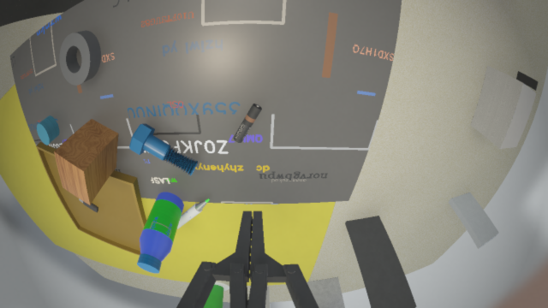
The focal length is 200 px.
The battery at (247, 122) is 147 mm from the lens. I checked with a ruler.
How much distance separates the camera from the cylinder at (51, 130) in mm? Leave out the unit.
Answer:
123
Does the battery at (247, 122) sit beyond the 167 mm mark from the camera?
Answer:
Nope.
